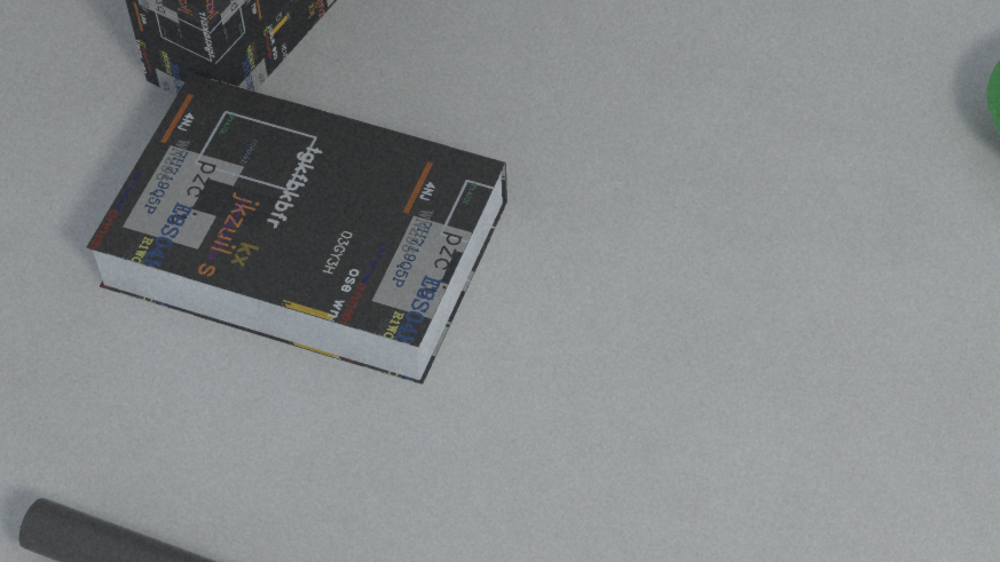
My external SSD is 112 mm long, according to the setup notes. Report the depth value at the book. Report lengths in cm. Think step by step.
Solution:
Real span: about 17.8 cm
Opposite edges: (131, 172), (472, 276)
Span in pixels = sqrt((472 - 131)^2 + (276 - 172)^2) = 357 px
Focal length: about 2000 px
Depth = focal length * real span / span in pixels = 2000 * 17.8 / 357 = 99.7 cm
